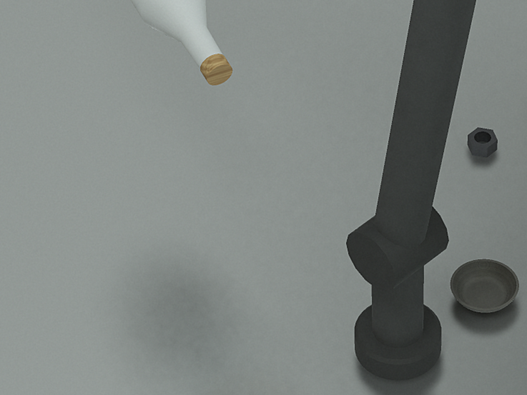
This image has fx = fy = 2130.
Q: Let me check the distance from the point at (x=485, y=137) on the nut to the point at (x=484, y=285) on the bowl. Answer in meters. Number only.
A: 0.24
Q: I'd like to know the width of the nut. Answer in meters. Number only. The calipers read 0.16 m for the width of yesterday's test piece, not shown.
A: 0.04
